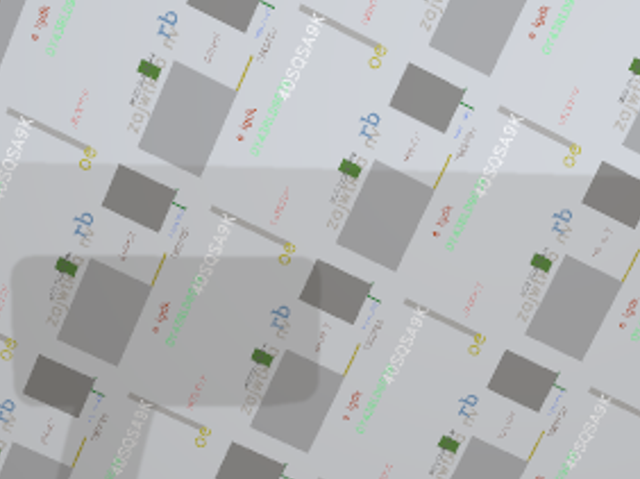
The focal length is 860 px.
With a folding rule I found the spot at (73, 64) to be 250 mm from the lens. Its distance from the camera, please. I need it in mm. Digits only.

250

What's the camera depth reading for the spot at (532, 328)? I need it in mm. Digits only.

239

